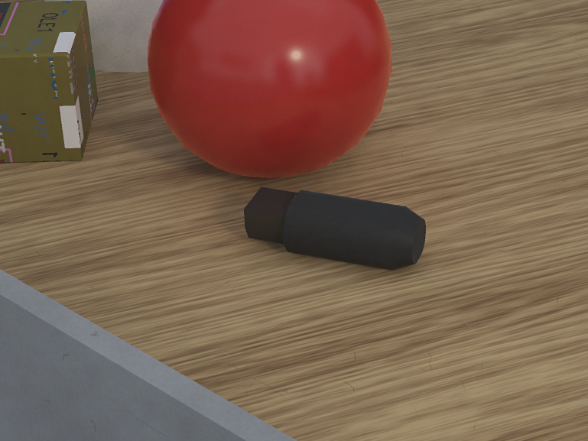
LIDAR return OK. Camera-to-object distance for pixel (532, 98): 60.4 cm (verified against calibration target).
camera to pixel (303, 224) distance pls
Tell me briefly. The camera sees pixel (303, 224) at a depth of 49.4 cm.
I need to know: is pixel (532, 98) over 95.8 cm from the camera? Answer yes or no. no
